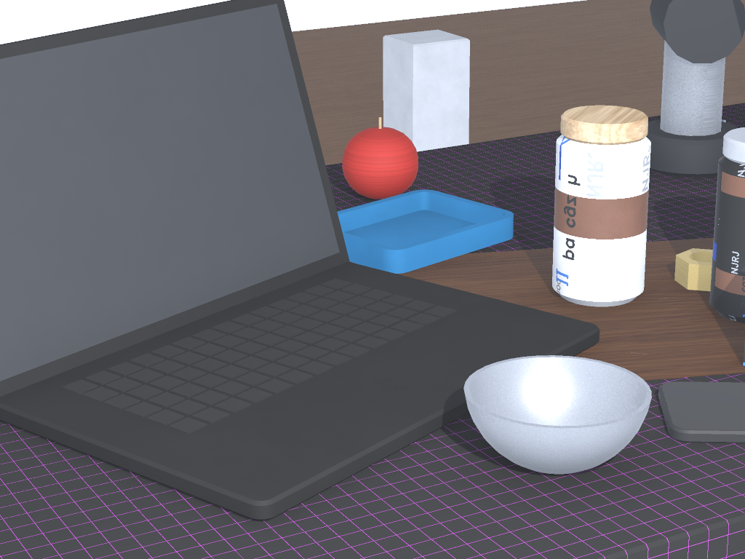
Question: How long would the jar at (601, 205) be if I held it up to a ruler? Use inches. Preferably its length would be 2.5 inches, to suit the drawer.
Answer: 5.7 inches

